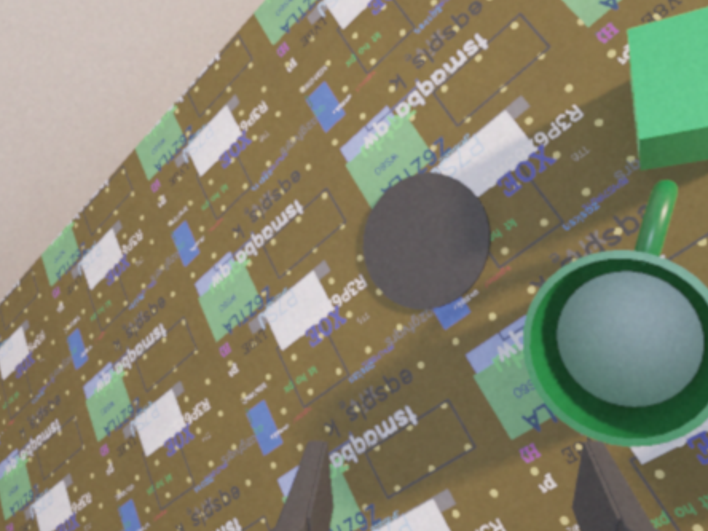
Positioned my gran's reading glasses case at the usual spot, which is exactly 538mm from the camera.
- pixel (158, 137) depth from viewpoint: 462mm
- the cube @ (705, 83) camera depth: 186mm
